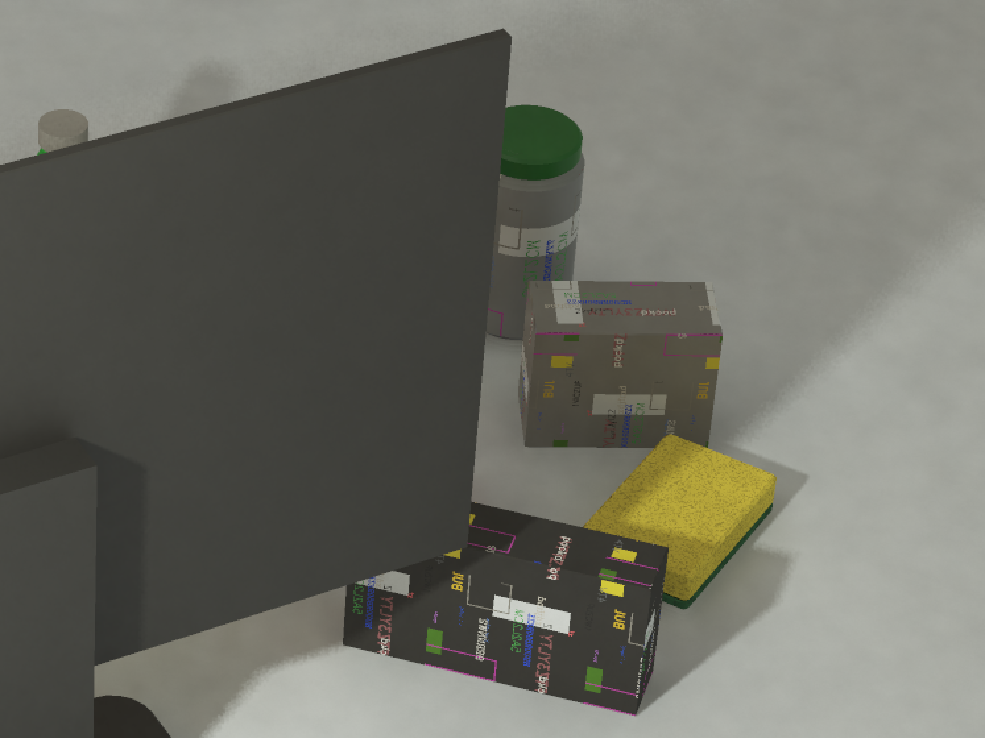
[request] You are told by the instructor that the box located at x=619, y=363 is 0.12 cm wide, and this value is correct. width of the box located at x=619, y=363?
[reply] Roughly 0.12 metres. The 0.12 cm figure must have the wrong number or unit.
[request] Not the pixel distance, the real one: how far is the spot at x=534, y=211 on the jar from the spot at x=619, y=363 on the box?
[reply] That's roughly 0.12 metres.
